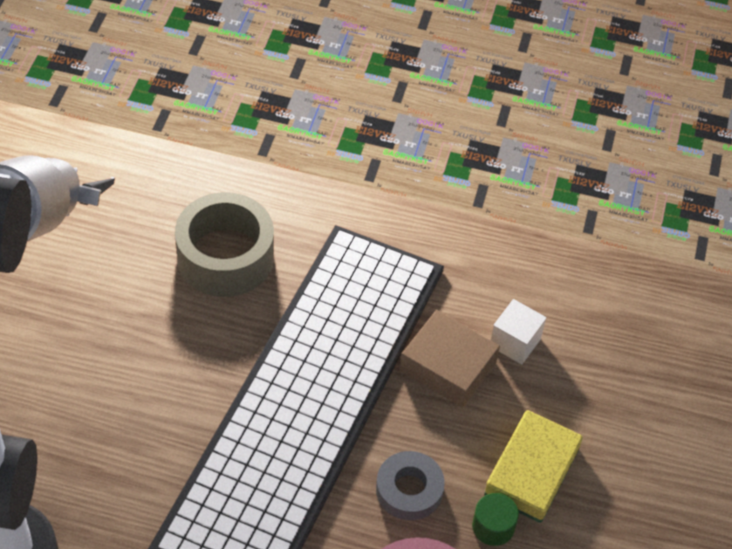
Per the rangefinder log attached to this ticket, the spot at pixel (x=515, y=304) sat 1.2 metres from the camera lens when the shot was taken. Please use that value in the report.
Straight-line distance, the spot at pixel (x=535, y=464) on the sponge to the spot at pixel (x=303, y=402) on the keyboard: 0.18 metres.
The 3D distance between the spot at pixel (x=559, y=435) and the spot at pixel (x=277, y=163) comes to 0.93 metres.
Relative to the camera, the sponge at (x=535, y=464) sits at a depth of 1.13 metres.
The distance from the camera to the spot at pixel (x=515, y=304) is 1.2 metres.
